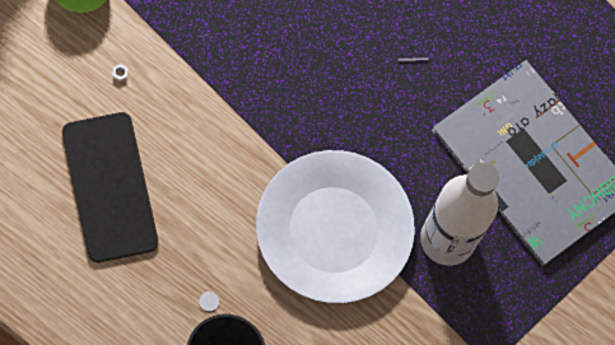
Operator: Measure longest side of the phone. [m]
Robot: Roughly 0.16 m.
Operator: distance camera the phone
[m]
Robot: Roughly 2.28 m from the viewpoint.
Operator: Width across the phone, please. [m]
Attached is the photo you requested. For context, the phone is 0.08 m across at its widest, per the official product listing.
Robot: 0.08 m
